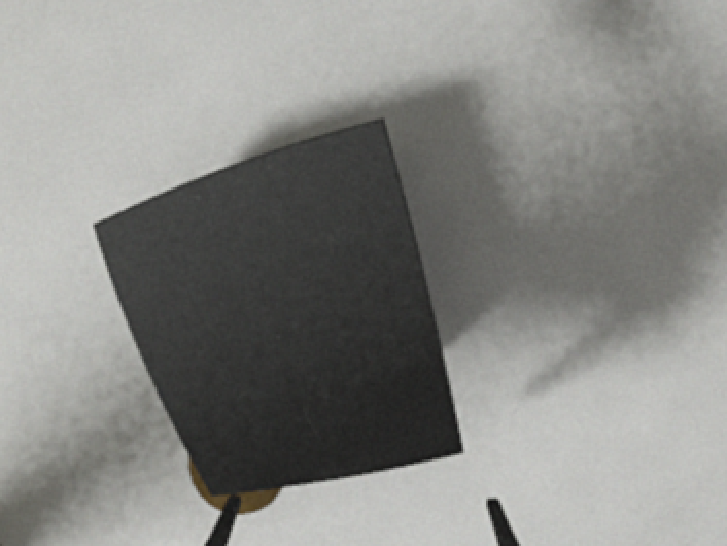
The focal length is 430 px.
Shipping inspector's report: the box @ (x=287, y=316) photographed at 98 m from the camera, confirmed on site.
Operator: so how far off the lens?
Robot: That 98 m doesn't fit this picture. I'd estimate 98 mm.
